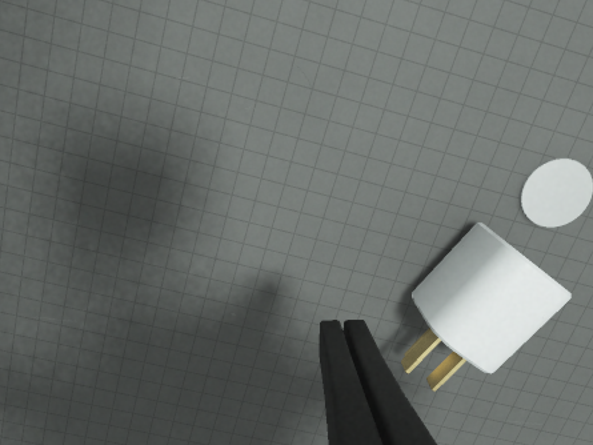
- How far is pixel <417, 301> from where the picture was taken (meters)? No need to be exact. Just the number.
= 0.18
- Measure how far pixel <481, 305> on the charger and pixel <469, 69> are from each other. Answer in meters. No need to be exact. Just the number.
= 0.08
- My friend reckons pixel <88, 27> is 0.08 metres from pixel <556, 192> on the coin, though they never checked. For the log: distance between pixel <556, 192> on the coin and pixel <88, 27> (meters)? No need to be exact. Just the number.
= 0.17
